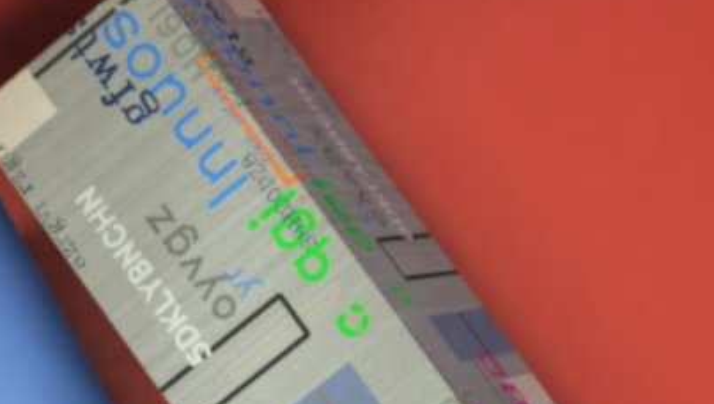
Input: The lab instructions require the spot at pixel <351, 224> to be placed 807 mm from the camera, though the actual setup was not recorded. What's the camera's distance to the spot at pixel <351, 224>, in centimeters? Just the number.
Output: 112.1
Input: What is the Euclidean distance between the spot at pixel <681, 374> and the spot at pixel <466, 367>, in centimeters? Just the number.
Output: 9.8
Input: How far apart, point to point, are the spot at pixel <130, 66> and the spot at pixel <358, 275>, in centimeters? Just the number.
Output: 8.6
